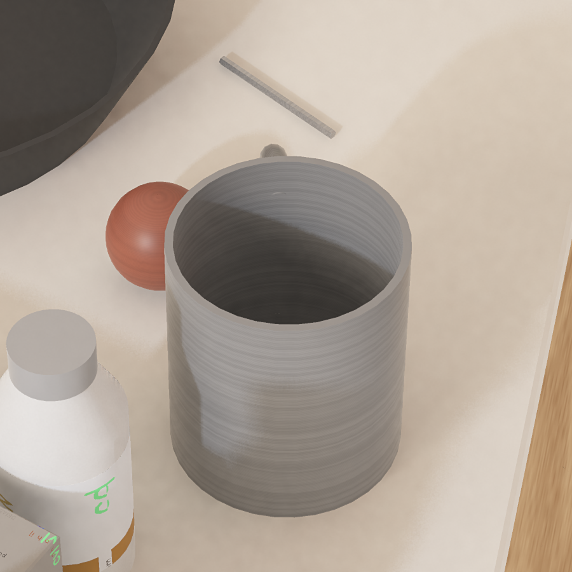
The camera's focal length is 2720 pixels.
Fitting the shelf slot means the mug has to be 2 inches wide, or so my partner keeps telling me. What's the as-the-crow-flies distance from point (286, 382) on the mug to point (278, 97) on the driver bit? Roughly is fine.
around 9 inches
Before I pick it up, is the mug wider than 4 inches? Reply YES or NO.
NO
